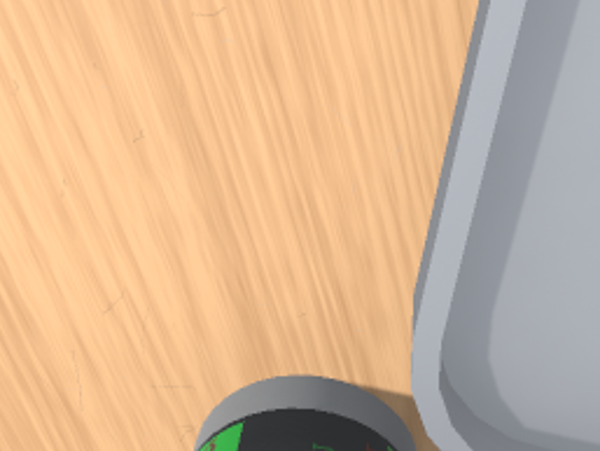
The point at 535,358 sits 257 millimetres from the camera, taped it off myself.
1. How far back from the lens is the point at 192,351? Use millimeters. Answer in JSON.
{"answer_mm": 271}
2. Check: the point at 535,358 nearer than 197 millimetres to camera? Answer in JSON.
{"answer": false}
